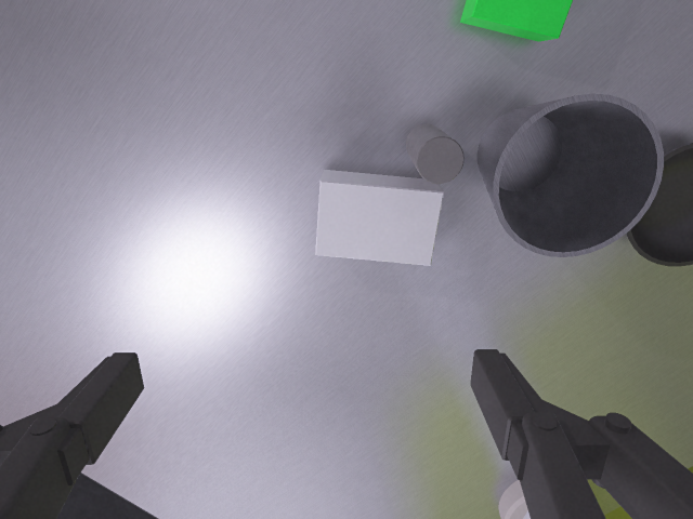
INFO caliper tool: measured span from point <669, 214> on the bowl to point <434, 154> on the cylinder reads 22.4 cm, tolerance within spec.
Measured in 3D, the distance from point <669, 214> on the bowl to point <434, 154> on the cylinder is 22.4 cm.
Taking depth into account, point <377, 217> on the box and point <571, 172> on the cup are 14.8 cm apart.
